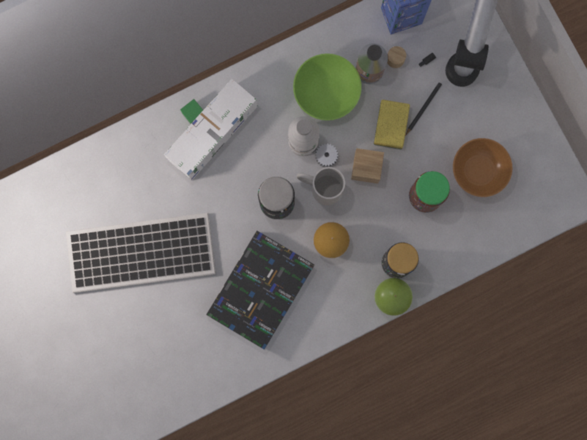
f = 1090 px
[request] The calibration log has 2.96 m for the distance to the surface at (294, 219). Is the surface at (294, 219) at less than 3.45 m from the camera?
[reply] yep
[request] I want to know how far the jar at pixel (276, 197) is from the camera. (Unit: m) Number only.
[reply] 2.79
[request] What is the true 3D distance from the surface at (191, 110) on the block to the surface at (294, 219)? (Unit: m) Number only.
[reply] 0.4
